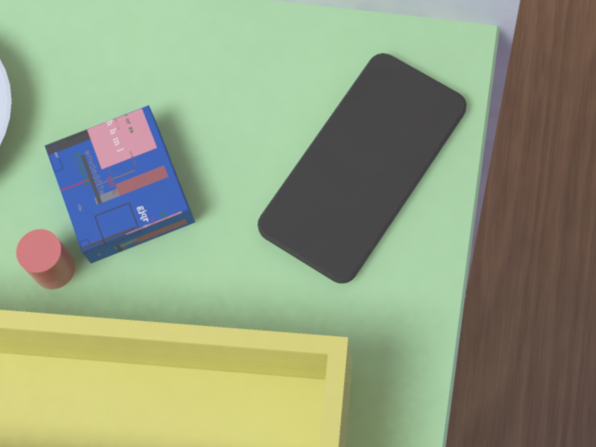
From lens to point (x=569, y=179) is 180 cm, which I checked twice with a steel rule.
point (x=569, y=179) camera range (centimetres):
180
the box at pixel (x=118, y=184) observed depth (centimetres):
96.1
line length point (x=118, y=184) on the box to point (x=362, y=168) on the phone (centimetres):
18.4
